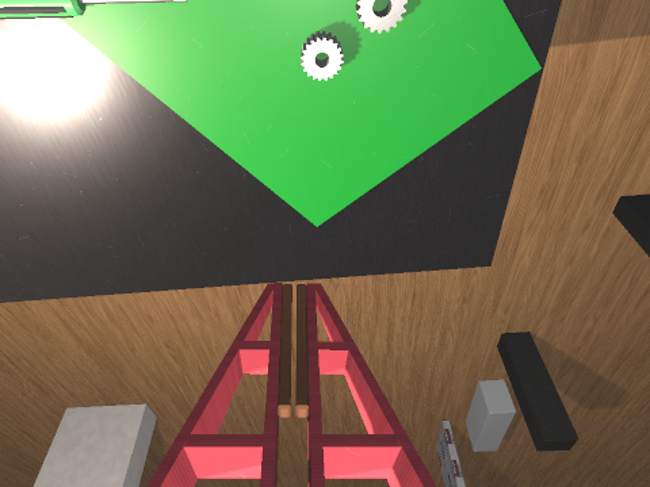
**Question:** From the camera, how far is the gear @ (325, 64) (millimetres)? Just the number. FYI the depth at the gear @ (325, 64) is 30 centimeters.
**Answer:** 300

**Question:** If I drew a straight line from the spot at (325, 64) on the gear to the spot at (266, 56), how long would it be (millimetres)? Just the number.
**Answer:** 44

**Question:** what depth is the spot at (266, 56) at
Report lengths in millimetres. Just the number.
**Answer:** 304

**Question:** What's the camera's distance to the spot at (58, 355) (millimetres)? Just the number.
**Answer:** 1918

